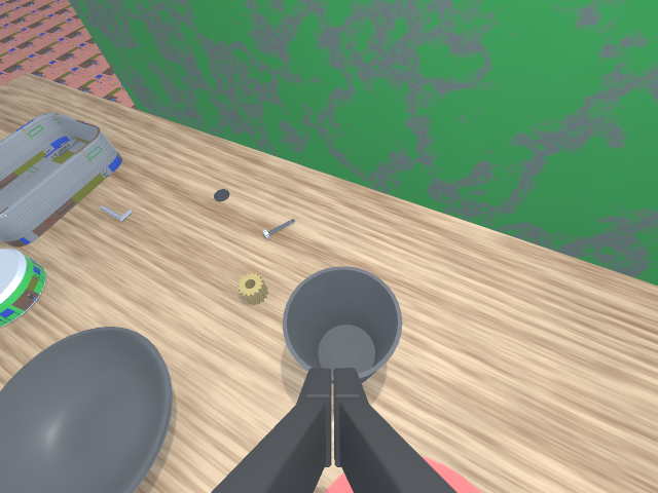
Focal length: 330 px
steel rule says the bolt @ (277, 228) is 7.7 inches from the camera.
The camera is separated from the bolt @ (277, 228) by 7.7 inches.
